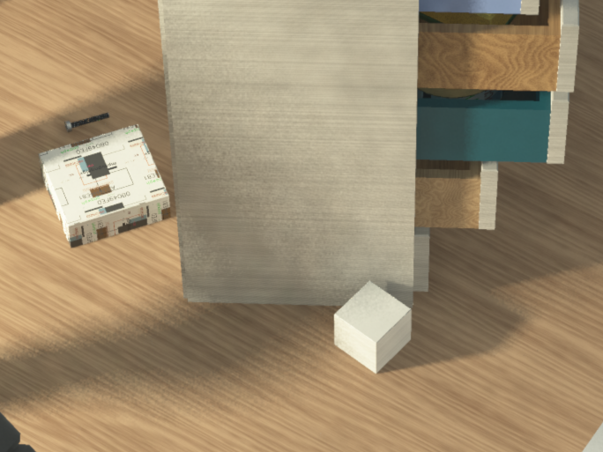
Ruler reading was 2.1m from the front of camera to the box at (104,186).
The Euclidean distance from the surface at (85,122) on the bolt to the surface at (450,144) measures 0.3m.
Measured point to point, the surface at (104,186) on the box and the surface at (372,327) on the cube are 0.2m apart.
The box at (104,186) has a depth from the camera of 2.1m.
